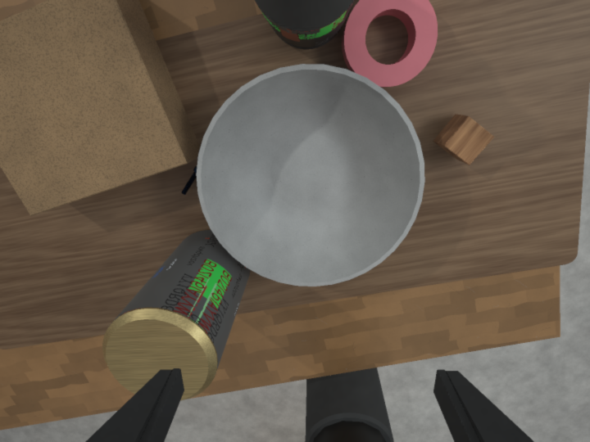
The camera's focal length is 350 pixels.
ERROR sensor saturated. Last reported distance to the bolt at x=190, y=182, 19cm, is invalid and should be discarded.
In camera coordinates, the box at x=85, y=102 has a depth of 22.9cm.
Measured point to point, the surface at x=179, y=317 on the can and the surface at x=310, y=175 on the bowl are 14.4cm apart.
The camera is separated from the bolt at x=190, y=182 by 28cm.
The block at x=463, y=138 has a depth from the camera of 24cm.
